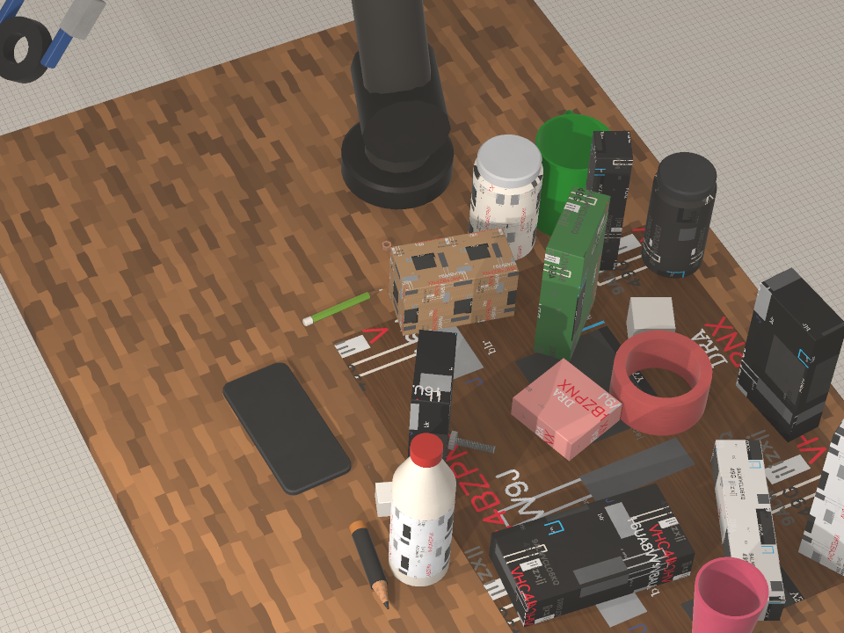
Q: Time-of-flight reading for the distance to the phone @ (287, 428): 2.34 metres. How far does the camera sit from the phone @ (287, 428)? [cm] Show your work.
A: Depth = 234.0 cm (as stated)
So the depth is 234.0 cm.
